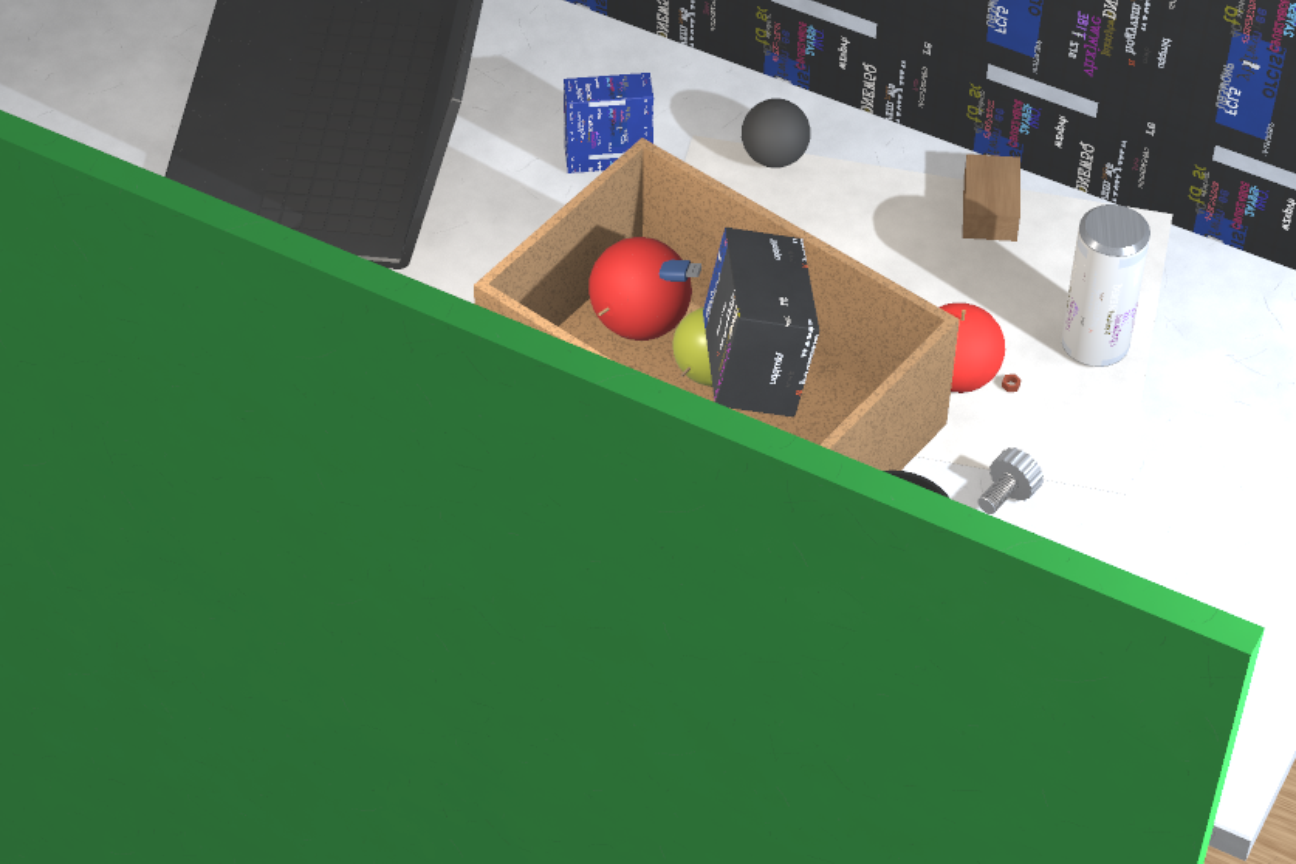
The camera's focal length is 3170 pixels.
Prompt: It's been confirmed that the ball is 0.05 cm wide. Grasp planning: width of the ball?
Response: It looks closer to 0.05 metres, so I'd double-check that 0.05 cm.

